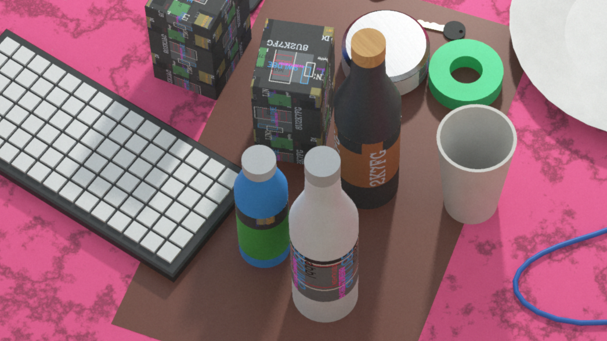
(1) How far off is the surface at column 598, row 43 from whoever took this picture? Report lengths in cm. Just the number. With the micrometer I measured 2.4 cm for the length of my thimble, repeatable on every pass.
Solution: 209
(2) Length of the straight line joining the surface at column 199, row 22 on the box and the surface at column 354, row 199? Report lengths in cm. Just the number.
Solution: 22
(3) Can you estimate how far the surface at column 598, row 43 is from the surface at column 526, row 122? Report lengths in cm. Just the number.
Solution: 12
